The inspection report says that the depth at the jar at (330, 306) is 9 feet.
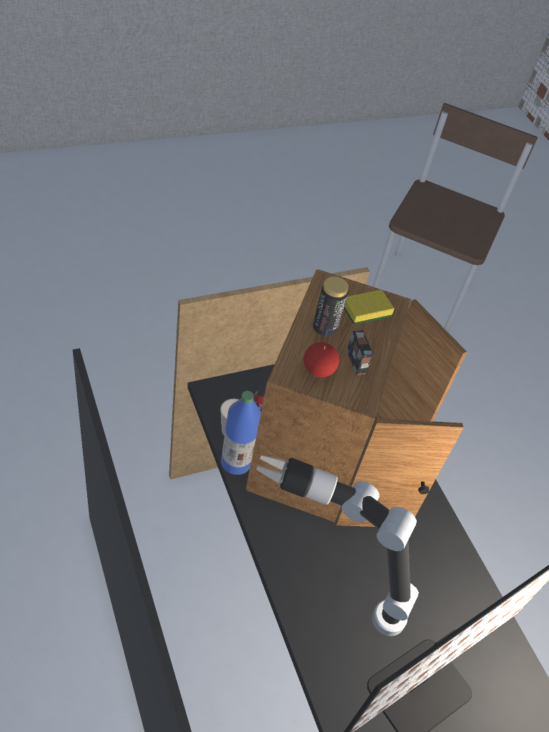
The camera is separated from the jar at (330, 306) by 9 feet.
